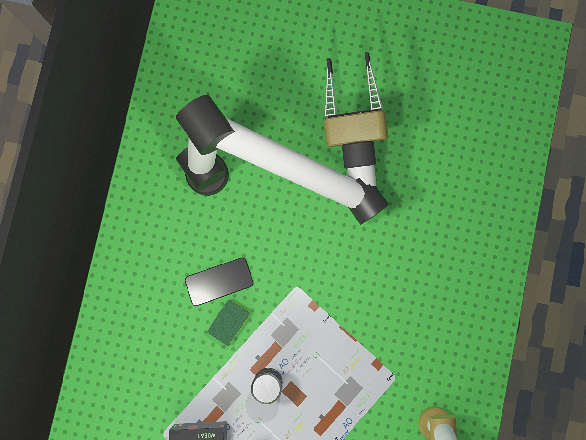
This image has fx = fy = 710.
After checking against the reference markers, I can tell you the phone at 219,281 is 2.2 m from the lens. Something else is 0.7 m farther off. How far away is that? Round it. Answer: 2.9 m
